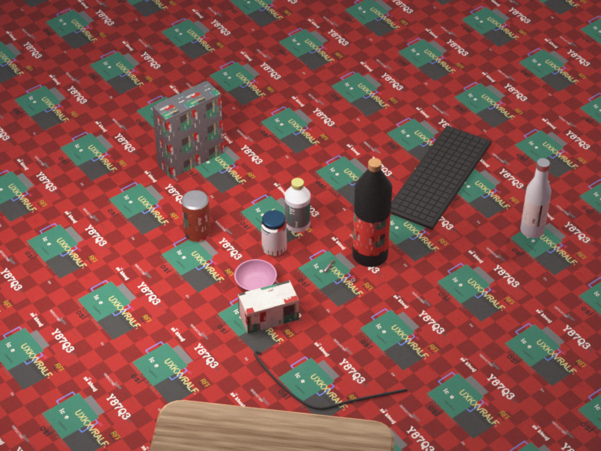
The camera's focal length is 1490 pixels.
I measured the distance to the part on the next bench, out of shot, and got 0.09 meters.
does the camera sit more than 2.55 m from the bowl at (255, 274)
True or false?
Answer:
true
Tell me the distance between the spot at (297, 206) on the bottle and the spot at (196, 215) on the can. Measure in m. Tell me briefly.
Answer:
approx 0.25 m
